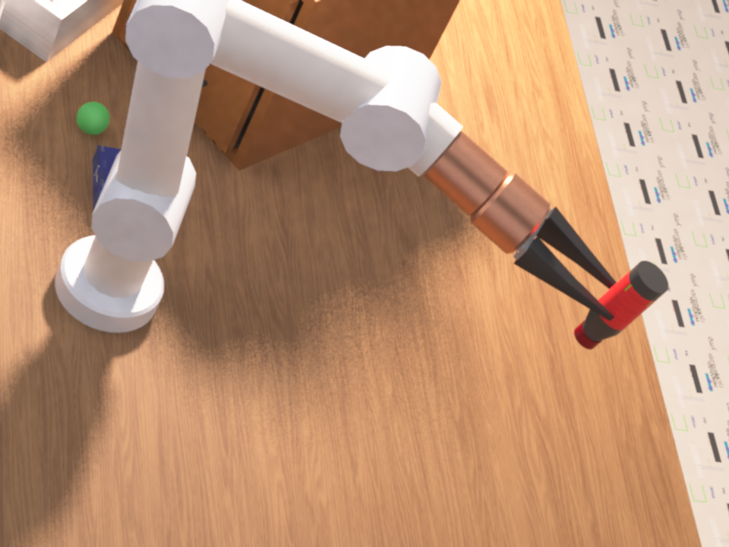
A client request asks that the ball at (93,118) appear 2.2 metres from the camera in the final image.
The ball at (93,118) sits 2.72 metres from the camera.
